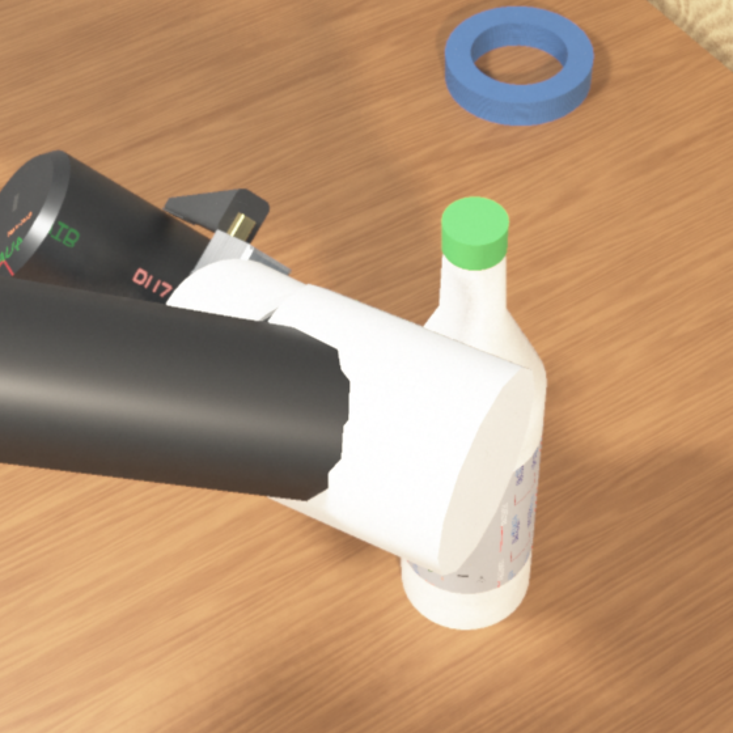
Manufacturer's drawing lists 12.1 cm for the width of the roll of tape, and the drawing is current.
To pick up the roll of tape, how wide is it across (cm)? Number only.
12.1
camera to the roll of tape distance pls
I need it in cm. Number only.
122.6
